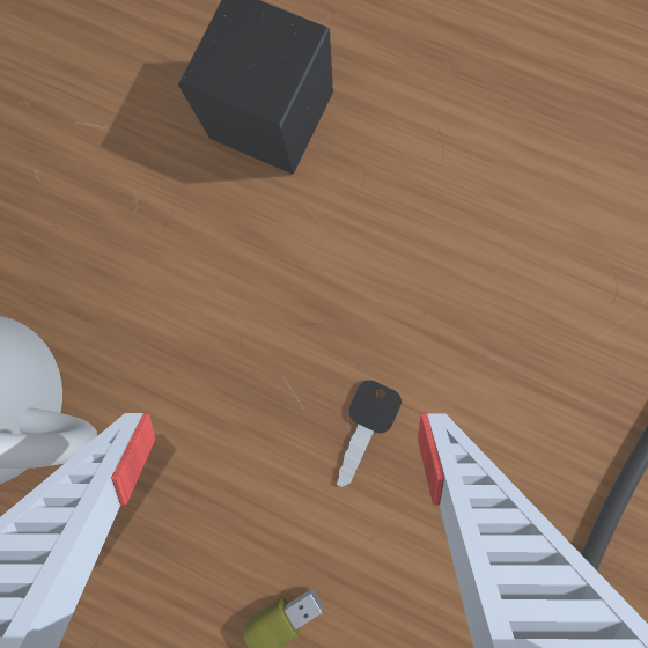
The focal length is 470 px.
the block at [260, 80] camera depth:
168 mm
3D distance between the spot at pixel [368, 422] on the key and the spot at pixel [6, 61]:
232 mm
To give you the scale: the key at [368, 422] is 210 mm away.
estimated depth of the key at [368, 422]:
210 mm
